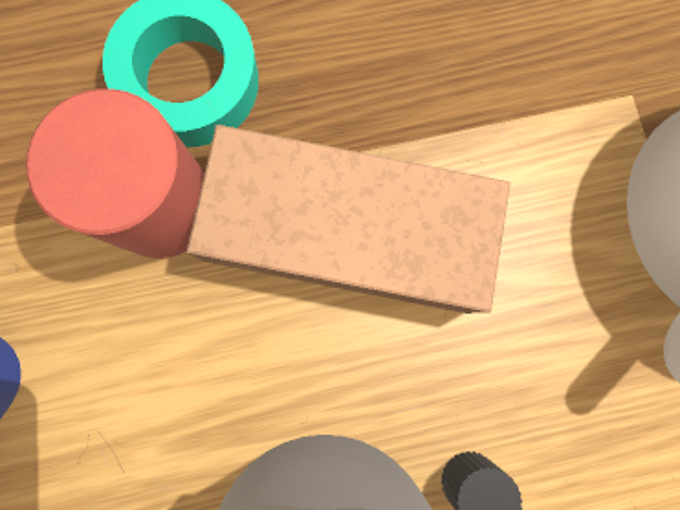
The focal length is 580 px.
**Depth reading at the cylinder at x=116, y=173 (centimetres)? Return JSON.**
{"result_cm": 14.8}

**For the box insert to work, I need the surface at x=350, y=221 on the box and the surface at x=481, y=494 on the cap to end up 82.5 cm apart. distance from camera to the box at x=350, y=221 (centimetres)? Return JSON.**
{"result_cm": 18}

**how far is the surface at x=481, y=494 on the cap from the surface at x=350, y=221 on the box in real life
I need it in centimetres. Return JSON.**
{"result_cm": 9.2}

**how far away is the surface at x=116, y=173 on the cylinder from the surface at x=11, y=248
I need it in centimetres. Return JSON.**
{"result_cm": 8.5}

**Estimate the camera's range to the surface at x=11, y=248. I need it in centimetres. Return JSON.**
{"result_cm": 20.5}

